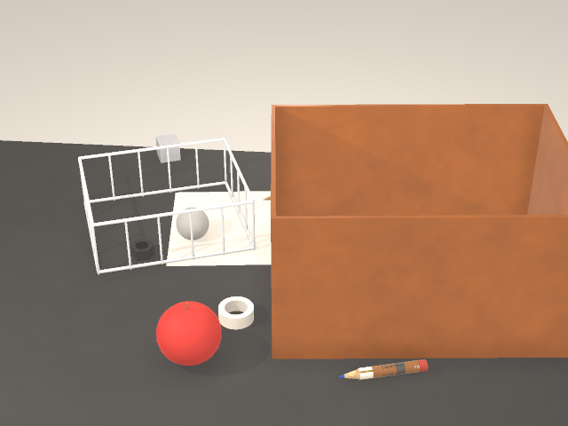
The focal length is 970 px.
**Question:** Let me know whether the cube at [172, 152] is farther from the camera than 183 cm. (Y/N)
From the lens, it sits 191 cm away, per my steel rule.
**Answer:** Y.

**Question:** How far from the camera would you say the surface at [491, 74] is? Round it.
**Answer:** 392 cm.

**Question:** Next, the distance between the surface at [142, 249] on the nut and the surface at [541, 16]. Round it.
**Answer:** 329 cm.

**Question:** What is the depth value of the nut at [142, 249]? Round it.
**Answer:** 163 cm.

